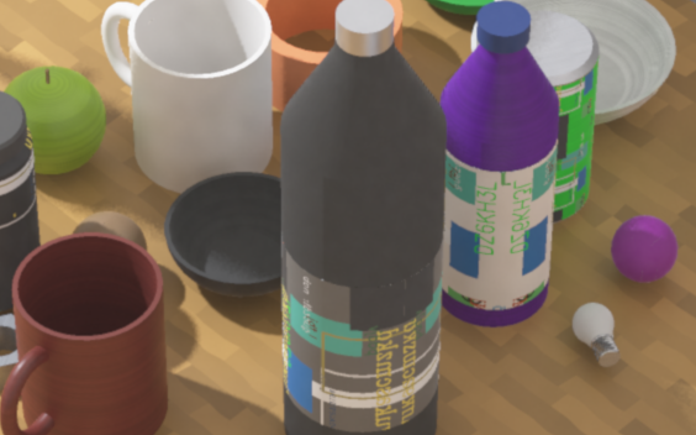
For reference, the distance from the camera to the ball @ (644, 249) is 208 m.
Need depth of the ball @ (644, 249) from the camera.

About 208 centimeters, going by the photo. Is 208 m a typo?

